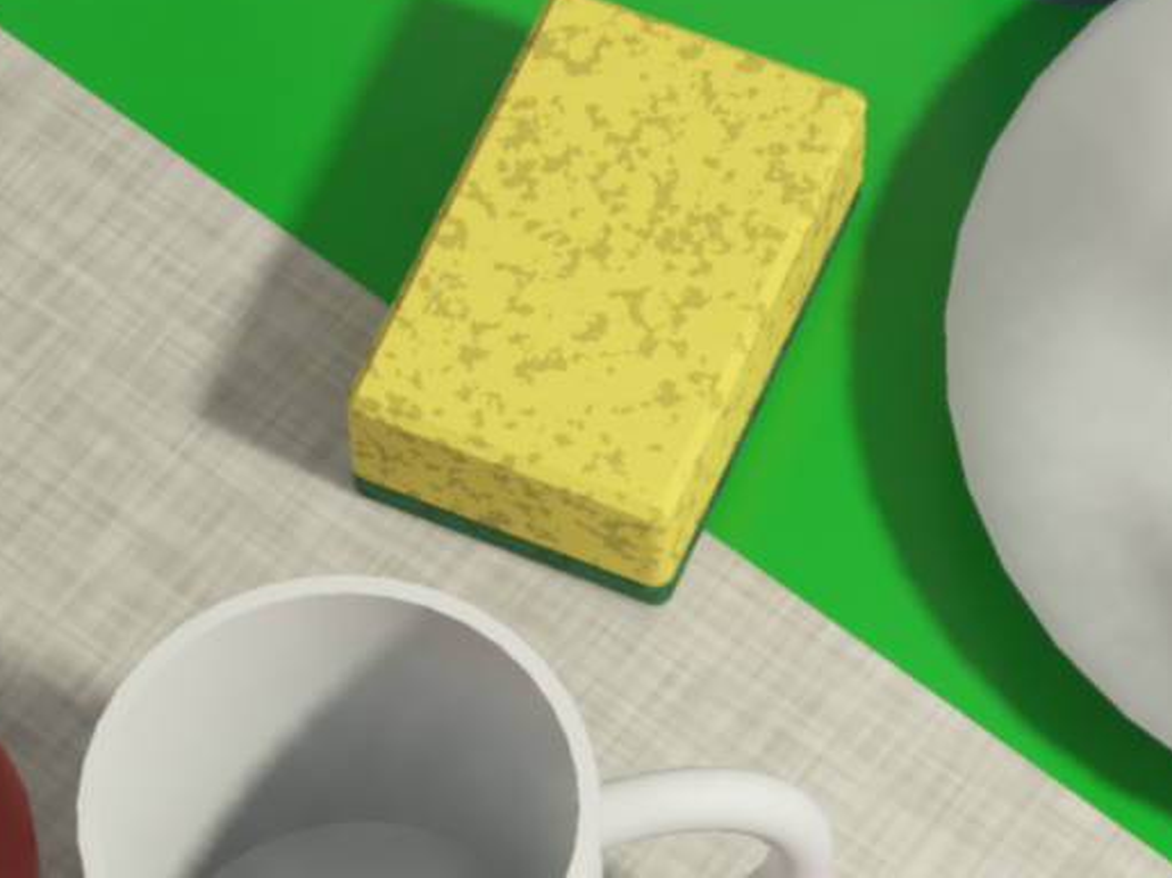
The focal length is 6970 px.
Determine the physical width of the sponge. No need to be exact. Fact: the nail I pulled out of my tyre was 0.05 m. It measures about 0.06 m.
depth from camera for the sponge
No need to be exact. 1.15 m from the camera.
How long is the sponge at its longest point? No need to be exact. Roughly 0.09 m.
